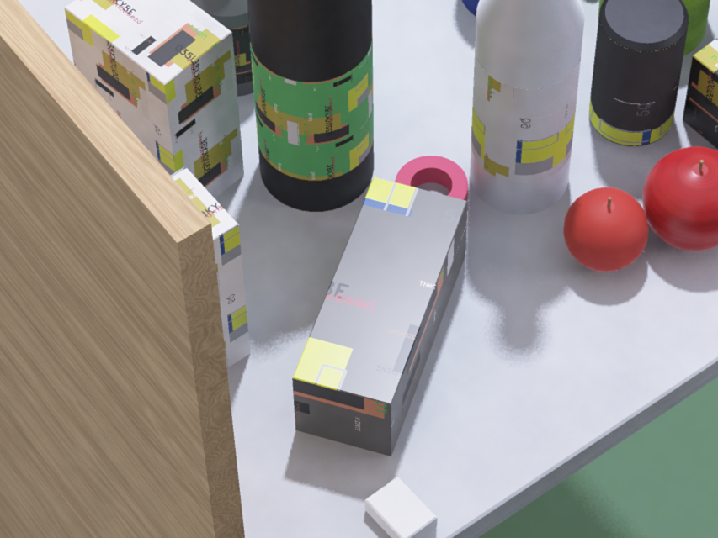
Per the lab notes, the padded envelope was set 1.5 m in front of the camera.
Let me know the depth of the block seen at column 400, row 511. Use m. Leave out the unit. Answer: 1.64
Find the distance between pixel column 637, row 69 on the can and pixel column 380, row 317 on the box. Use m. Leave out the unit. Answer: 0.28
